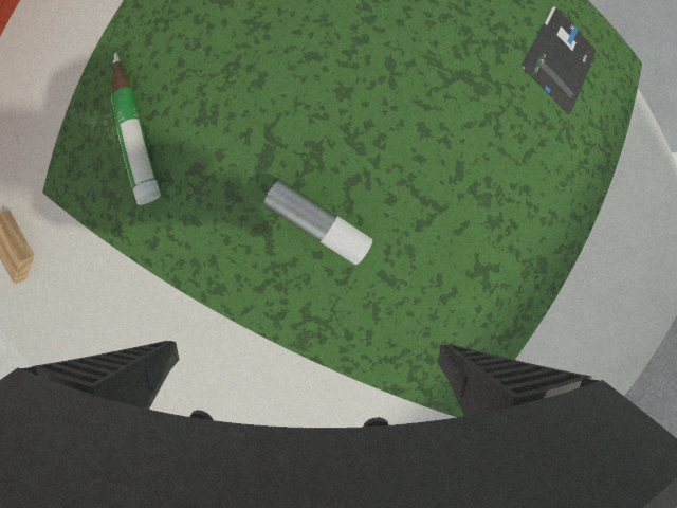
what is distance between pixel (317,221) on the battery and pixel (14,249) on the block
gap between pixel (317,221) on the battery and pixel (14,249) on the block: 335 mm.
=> 335 mm.
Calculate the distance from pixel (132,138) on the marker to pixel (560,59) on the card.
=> Approximately 367 mm.
